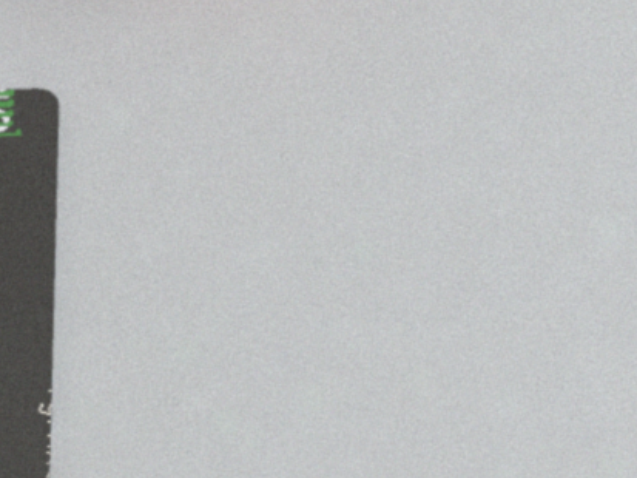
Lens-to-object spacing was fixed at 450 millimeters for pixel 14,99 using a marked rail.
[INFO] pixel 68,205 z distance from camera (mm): 439
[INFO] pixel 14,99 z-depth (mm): 450
